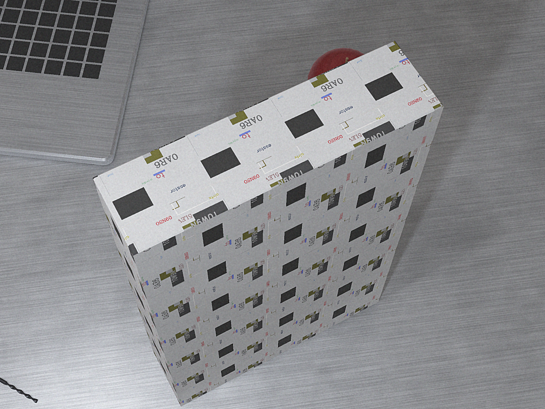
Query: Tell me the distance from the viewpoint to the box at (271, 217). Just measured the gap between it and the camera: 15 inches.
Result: 15 inches
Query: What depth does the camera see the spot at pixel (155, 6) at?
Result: 27.2 inches
